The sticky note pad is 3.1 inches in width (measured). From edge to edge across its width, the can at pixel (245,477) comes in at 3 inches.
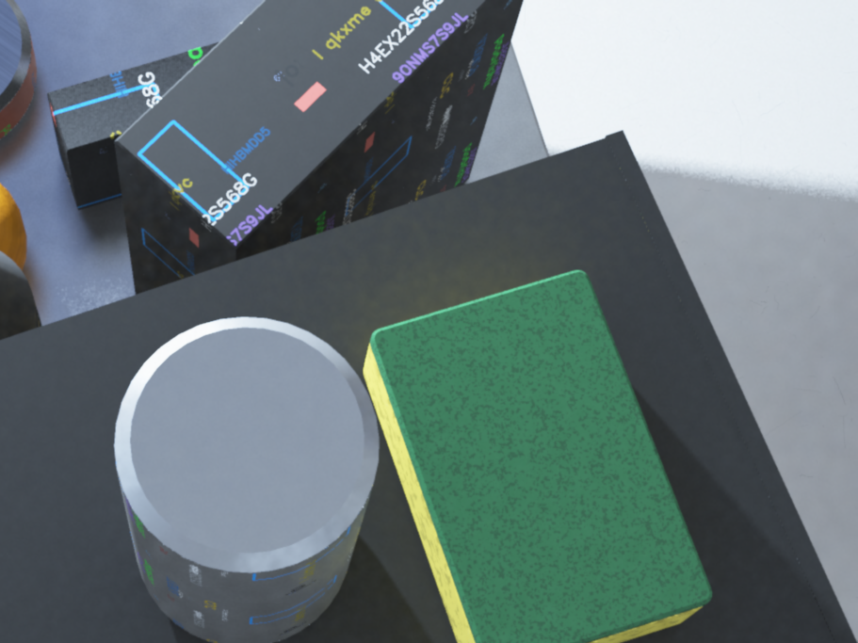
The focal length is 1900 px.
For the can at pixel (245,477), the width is 3 inches.
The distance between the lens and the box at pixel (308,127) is 31.7 inches.
